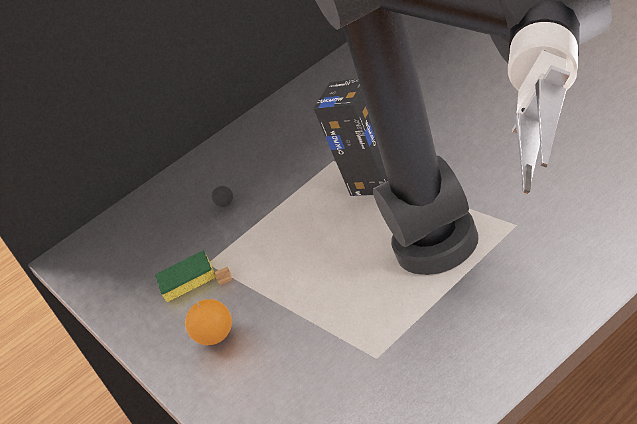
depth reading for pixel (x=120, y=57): 184.8 cm
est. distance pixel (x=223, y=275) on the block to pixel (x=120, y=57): 52.4 cm
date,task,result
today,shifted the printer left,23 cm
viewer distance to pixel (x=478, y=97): 176.5 cm
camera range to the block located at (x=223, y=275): 158.6 cm
